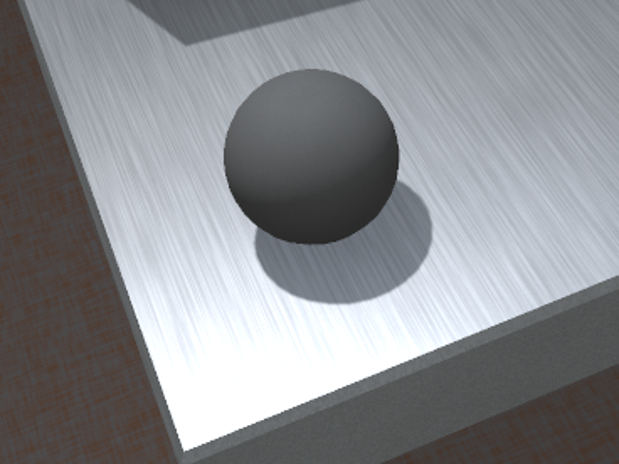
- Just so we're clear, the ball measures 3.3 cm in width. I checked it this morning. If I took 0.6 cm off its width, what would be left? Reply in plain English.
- Going by the figure you gave, it's 2.7 cm.
